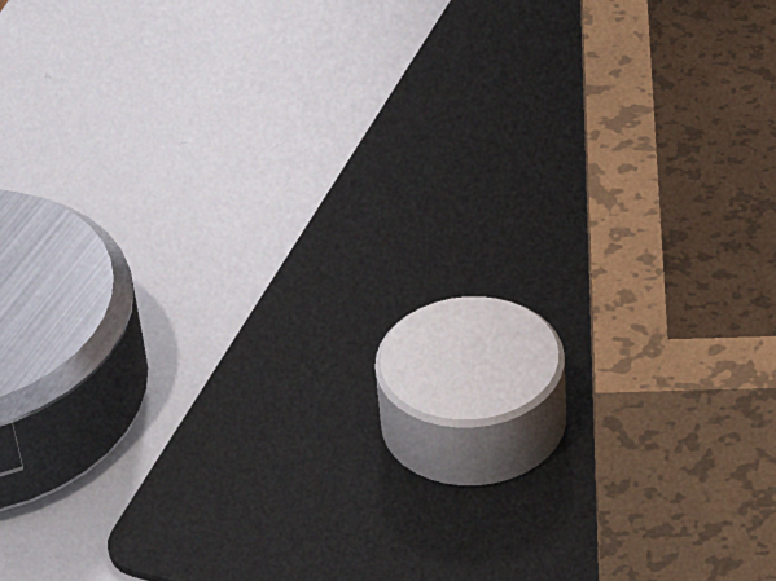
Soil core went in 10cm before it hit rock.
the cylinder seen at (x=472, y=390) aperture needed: 4cm.
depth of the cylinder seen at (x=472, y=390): 63cm.
